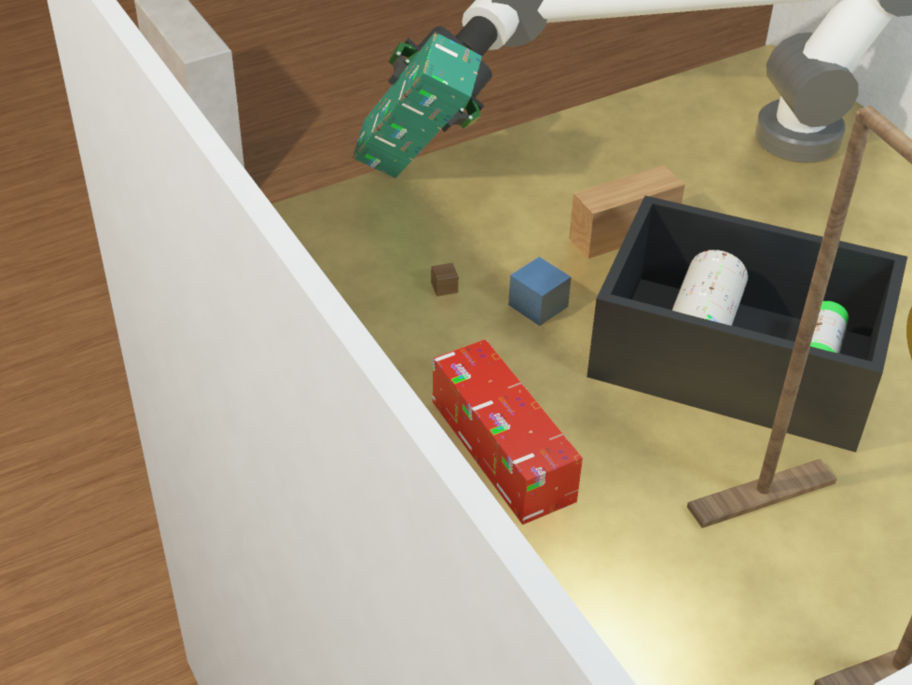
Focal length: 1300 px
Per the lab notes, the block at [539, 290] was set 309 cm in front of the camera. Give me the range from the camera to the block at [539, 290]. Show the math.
Depth ≈ 309.0 cm (as stated)
No estimate is needed, so the answer is 309.0 cm.
